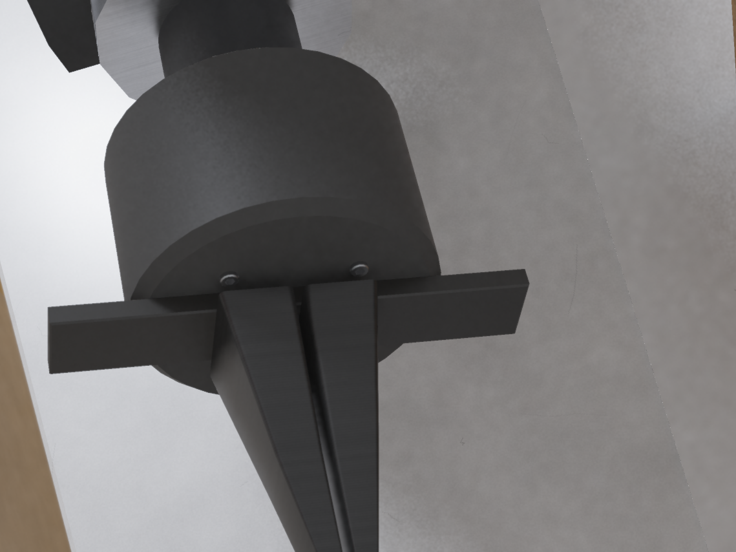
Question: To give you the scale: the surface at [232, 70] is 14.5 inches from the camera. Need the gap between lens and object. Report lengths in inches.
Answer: 14.5

